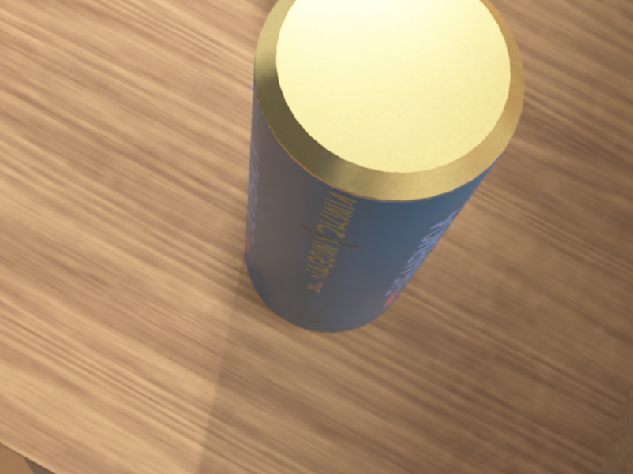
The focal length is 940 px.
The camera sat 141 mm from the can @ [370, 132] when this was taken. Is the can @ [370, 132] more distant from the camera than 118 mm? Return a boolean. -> true
